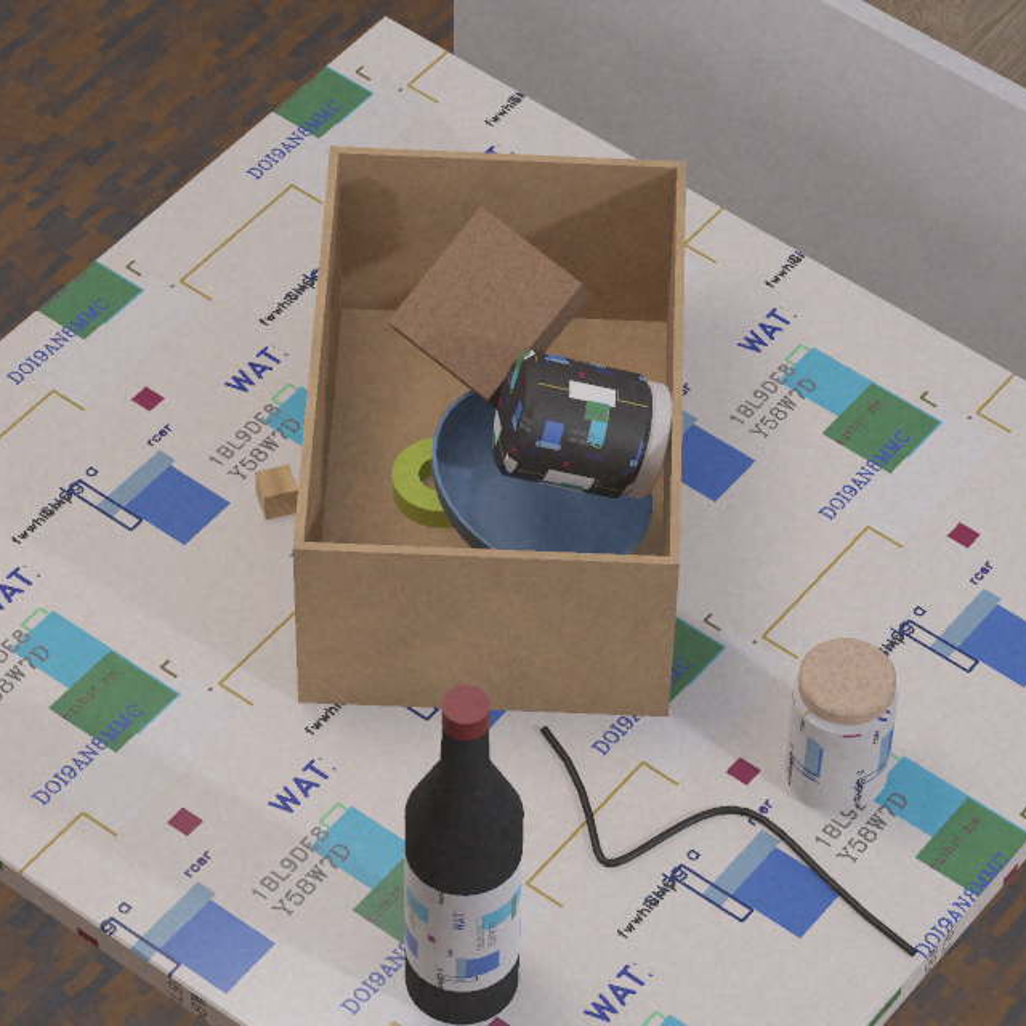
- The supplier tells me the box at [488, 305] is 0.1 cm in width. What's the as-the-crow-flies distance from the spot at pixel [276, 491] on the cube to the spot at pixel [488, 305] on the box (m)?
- About 0.22 meters
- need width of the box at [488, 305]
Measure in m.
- It looks closer to 0.1 meters, so I'd double-check that 0.1 cm.
